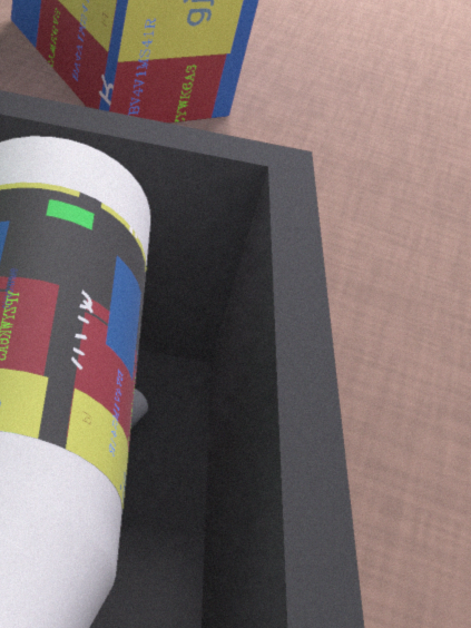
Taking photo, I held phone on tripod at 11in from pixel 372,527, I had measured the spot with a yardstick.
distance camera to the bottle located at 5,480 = 6.3in
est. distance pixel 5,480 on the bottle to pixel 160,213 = 5.1in
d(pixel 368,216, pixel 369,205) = 0.3in
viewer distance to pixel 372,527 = 11in
